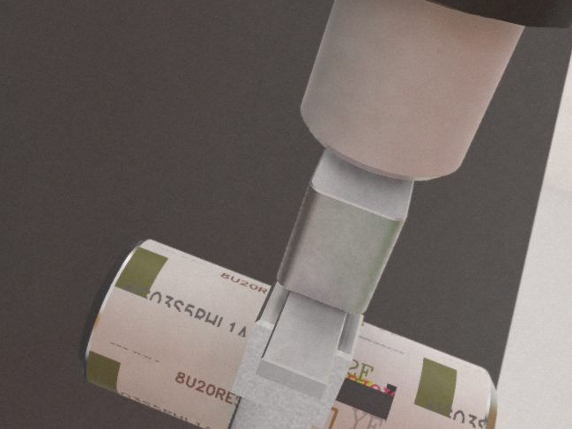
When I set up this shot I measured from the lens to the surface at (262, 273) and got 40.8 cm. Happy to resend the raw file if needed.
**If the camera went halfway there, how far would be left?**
20.4 cm.

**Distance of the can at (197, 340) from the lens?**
Roughly 20.6 cm.

